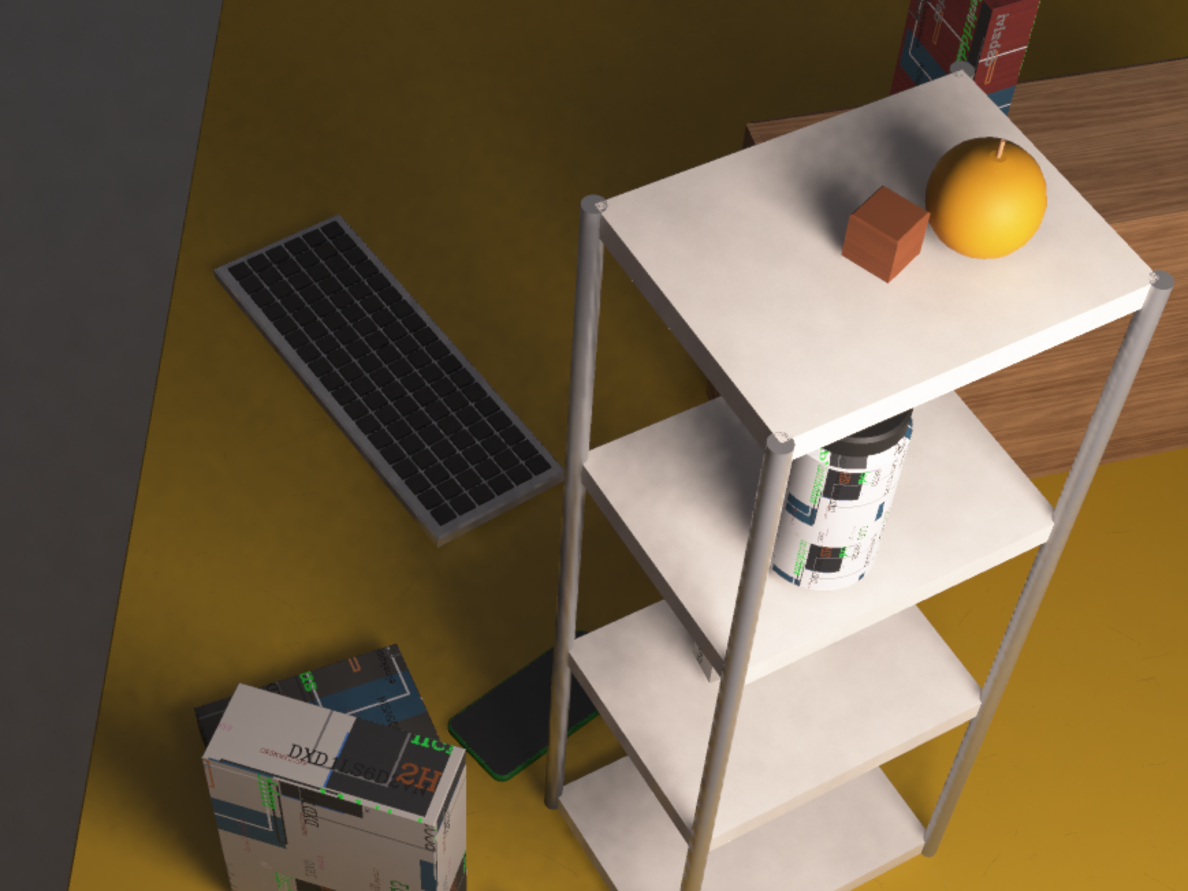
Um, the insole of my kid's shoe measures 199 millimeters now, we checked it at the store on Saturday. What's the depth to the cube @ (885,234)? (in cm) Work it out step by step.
Physical size ≈ 4.0 cm
Edges: (852, 214), (918, 254)
Size in the image = √((918 − 852)² + (254 − 214)²) = 77 px
Focal length ≈ 1990 px
Depth = focal length × physical size ÷ size in the image = 1990 × 4.0 ÷ 77 = 103.4 cm
